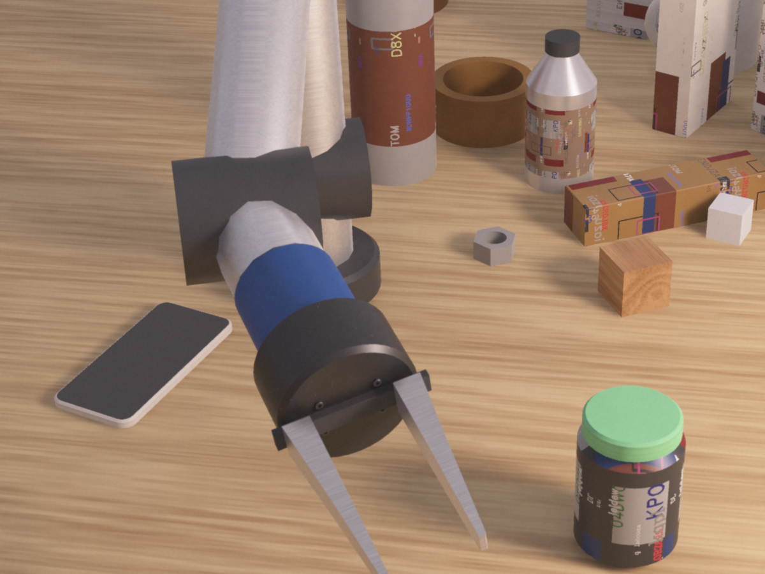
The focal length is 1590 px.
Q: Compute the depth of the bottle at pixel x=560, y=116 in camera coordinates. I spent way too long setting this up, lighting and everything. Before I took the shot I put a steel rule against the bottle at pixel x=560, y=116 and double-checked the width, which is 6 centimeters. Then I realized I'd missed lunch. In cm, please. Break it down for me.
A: True size = 6.0 cm (your figure)
Opposite edges: (525, 110), (595, 112)
Size in the image = sqrt((595 - 525)^2 + (112 - 110)^2) = 70 px
Depth = focal length * true size / size in the image = 1590 * 6.0 / 70 = 136.3 cm
